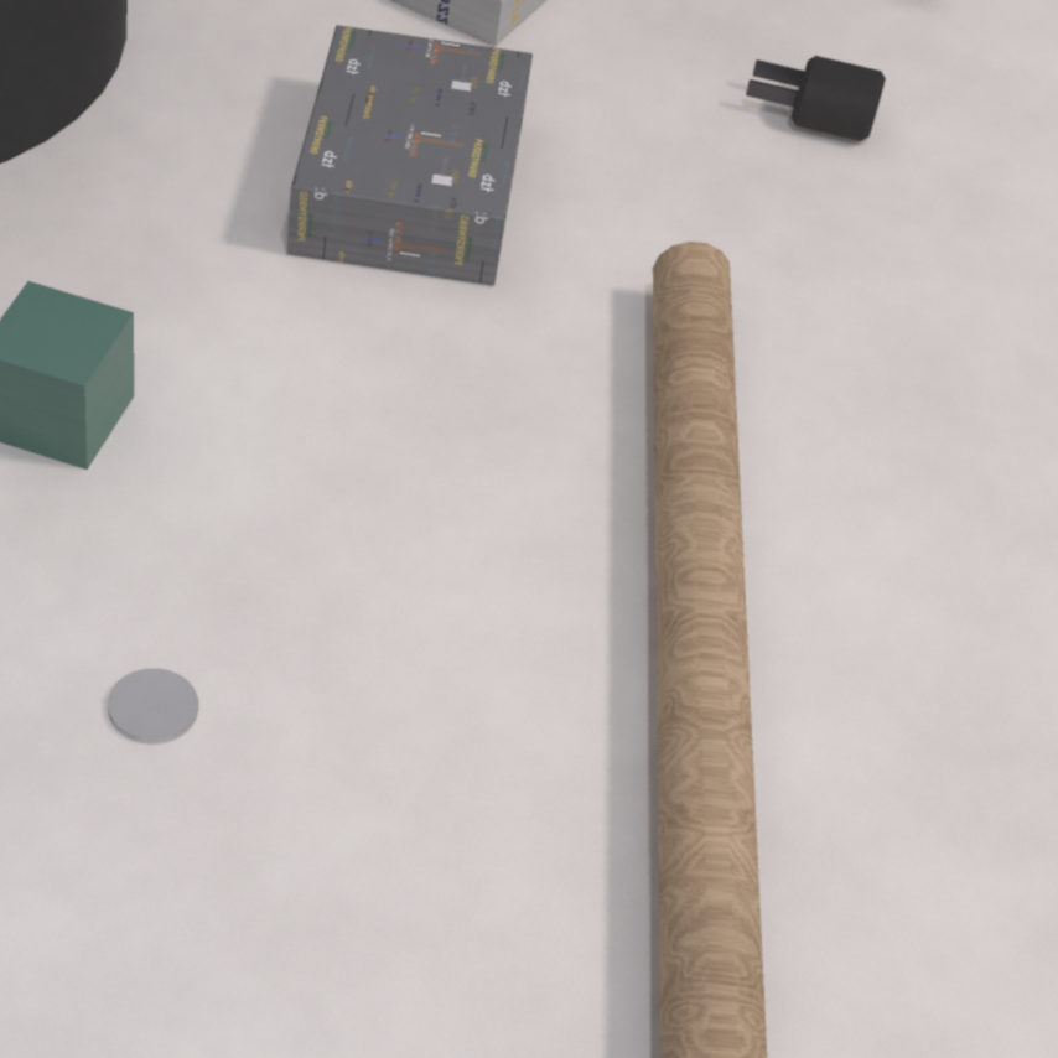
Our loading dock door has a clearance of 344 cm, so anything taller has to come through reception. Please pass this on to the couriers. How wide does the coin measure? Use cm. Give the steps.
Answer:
Distance ≈ 59.2 cm
Edge pixels: (108, 706), (198, 706)
Apparent size = 198 - 108 = 90 px
Focal length ≈ 2210 px
Real size = distance × apparent size / focal length = 59.2 × 90 / 2210 = 2.4 cm
